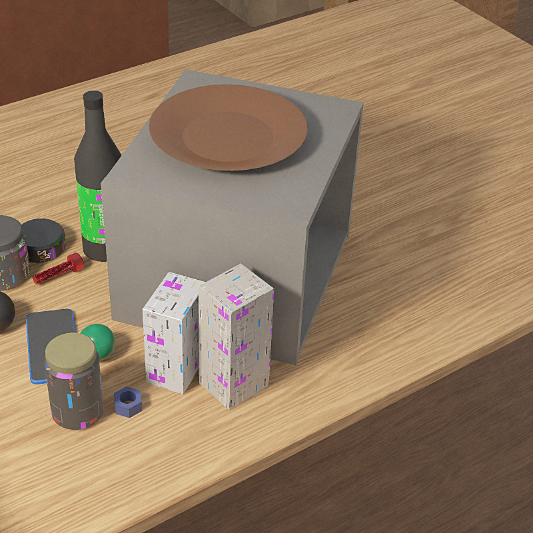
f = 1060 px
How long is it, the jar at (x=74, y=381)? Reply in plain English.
The longest visible dimension of the jar at (x=74, y=381) is 0.14 m.
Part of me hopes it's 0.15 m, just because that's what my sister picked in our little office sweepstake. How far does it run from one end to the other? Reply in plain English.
The longest visible dimension of the jar at (x=74, y=381) is 0.14 m.
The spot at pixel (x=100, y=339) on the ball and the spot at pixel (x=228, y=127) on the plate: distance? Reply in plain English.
The spot at pixel (x=100, y=339) on the ball and the spot at pixel (x=228, y=127) on the plate are 0.38 m apart.
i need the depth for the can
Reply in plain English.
In camera coordinates, the can has a depth of 1.78 m.
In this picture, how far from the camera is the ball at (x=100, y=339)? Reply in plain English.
Measured from the camera, the ball at (x=100, y=339) is 1.58 m away.
